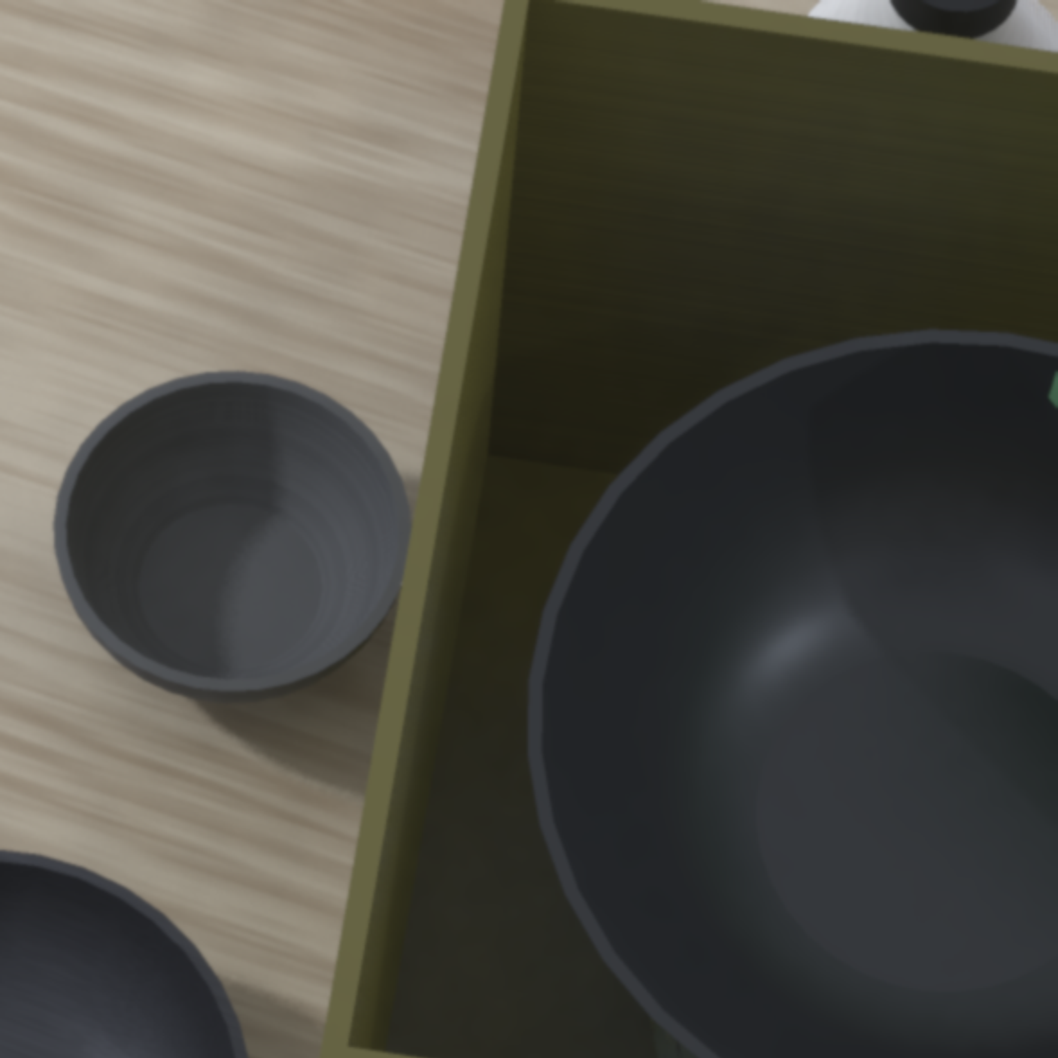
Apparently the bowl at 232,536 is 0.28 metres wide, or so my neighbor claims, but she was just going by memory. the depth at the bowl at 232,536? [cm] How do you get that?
Physical size ≈ 8.5 cm
Edges: (111, 413), (353, 654)
Apparent size = √((353 − 111)² + (654 − 413)²) = 342 px
Focal length ≈ 7650 px
Depth = focal length × physical size / apparent size = 7650 × 8.5 / 342 = 190.1 cm
